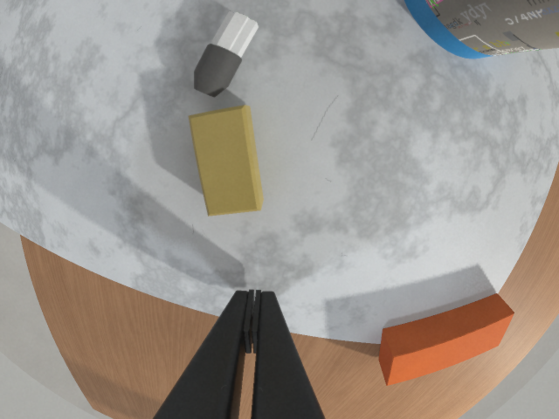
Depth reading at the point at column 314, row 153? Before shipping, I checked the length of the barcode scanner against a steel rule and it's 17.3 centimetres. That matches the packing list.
10.4 centimetres
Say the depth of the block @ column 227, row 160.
9 centimetres
